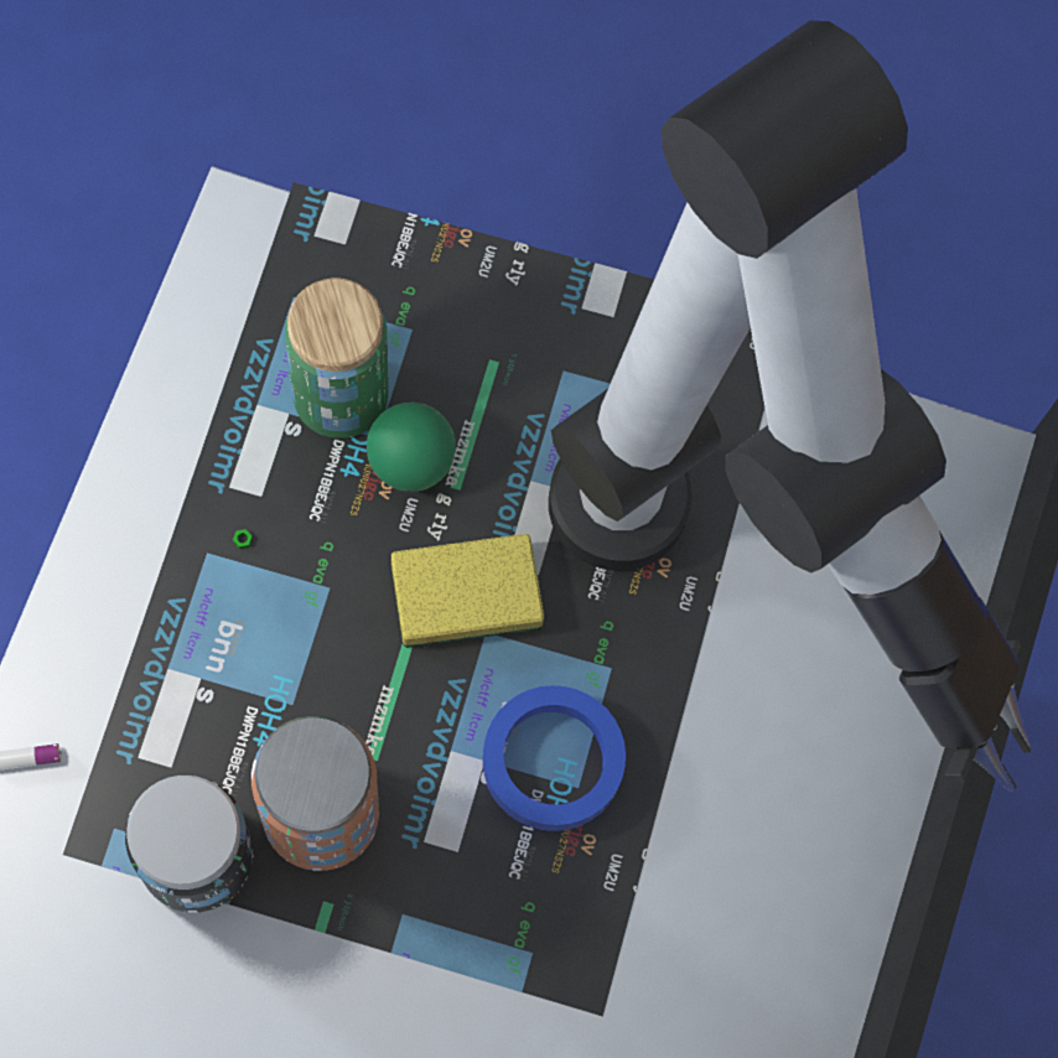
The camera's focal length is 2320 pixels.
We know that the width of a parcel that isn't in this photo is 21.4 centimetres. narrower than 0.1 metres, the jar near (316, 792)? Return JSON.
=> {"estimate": true}
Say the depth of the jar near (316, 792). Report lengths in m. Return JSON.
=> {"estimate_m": 1.59}
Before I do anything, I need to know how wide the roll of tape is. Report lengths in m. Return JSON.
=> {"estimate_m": 0.1}
